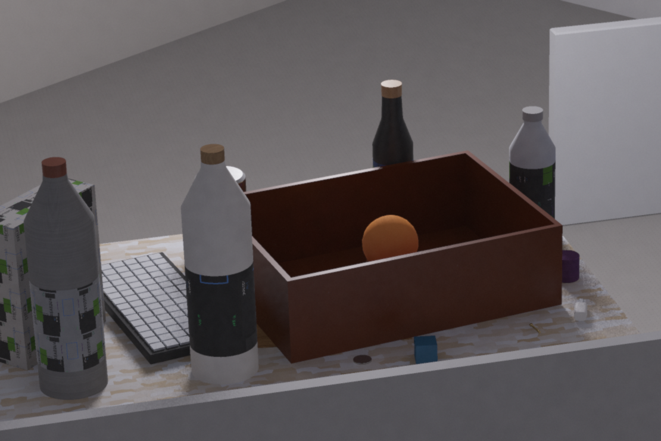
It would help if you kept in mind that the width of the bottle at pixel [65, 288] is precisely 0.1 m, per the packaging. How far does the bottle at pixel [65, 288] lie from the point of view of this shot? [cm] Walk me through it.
Actual size ≈ 10.0 cm, as given
Endpoints: (29, 281), (99, 274)
Size in pixels = √((99 − 29)² + (281 − 274)²) = 70 px
Focal length ≈ 2190 px
Distance from the camera = focal length × actual size / size in pixels = 2190 × 10.0 / 70 = 312.9 cm
